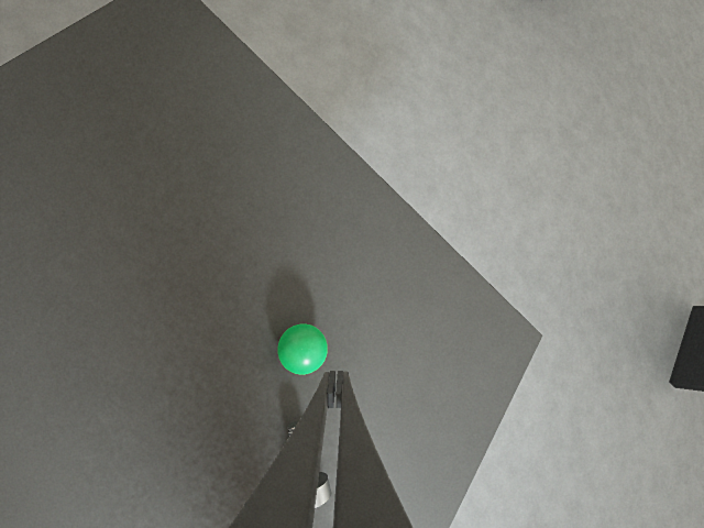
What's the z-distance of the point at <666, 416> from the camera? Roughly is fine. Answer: 153 cm
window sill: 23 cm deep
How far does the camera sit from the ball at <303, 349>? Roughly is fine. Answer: 28 cm
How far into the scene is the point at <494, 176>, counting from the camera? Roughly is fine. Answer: 139 cm
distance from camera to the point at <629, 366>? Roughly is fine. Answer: 149 cm
